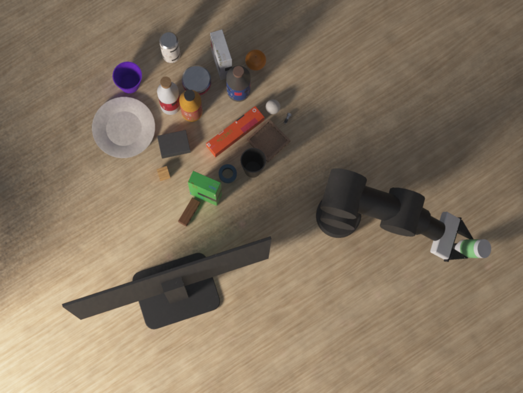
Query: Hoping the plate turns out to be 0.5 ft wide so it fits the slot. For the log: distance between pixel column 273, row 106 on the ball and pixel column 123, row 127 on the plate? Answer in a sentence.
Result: The distance is about 1.4 ft.
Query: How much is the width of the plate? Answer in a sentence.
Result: That'd be about 0.6 ft.
